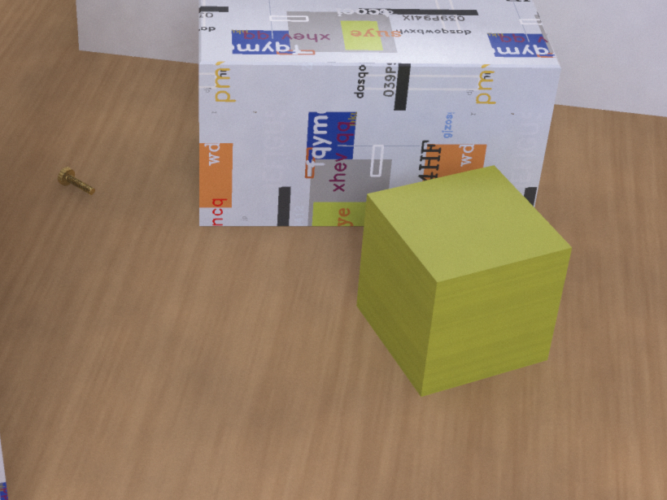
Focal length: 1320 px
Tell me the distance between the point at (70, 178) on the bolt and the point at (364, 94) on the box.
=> 124 mm
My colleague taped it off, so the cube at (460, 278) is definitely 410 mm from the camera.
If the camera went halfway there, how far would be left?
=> 205 mm
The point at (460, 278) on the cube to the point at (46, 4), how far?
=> 310 mm
